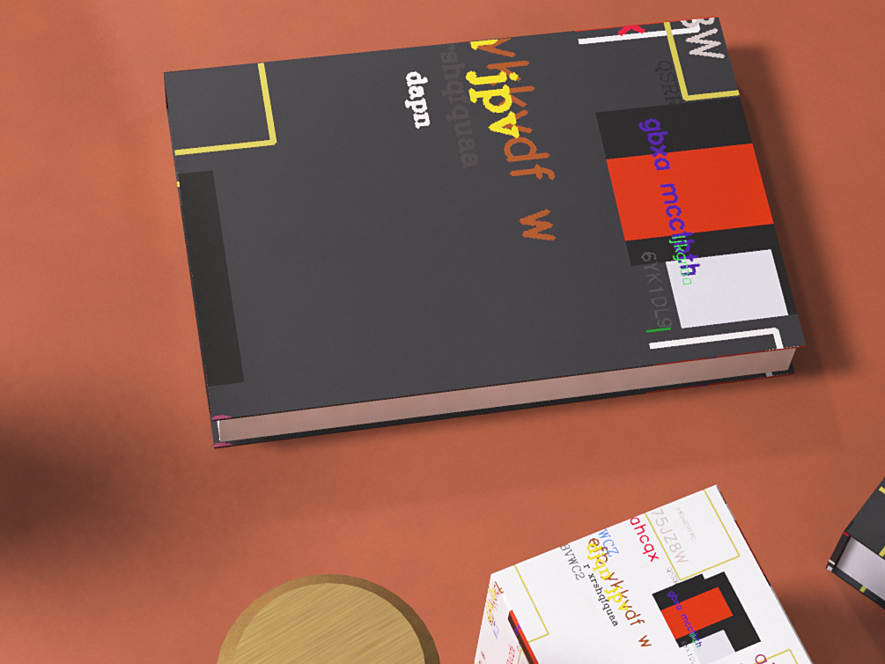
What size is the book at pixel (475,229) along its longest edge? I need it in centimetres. 18.3
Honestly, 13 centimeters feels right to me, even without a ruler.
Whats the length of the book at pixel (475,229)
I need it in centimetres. 18.3
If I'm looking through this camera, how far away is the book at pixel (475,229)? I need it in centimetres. 76.7
